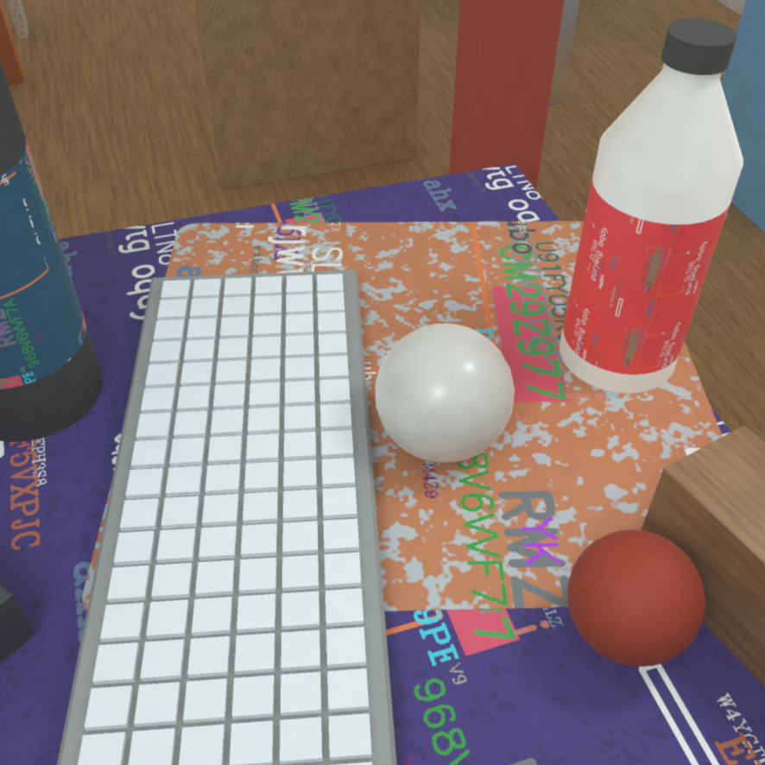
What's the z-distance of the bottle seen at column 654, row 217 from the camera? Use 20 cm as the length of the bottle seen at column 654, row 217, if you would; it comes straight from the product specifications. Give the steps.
Actual size = 20.0 cm (your figure)
Endpoints: (595, 386), (714, 21)
Size in the image = √((714 - 595)² + (386 - 21)²) = 384 px
Focal length ≈ 850 px
Depth = focal length × actual size / size in the image = 850 × 20.0 / 384 = 44.3 cm
